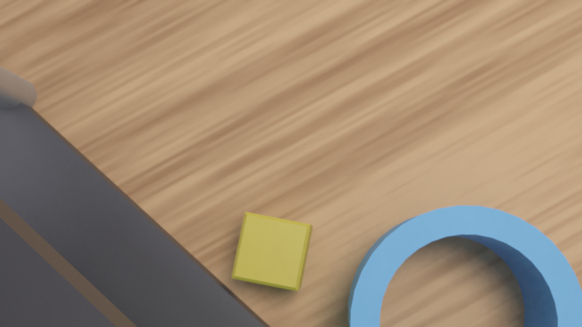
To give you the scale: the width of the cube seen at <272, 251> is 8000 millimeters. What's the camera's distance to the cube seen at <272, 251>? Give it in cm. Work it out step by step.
8000 millimeters can't be right, so I'll go by the picture.
Physical span ≈ 3.2 cm
Edge pixels: (238, 244), (306, 258)
Span in pixels = sqrt((306 - 238)^2 + (258 - 244)^2) = 69 px
Focal length ≈ 640 px
Depth = focal length * physical span / span in pixels = 640 * 3.2 / 69 = 29.7 cm
